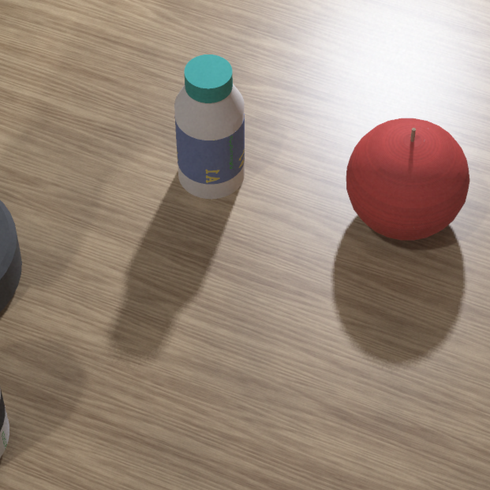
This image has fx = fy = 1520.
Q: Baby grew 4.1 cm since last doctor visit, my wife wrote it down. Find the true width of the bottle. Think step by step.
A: Distance from the camera ≈ 96.6 cm
Endpoints: (175, 126), (244, 126)
Size in pixels = 244 - 175 = 69 px
Physical size = distance from the camera × size in pixels / focal length = 96.6 × 69 / 1520 = 4.4 cm
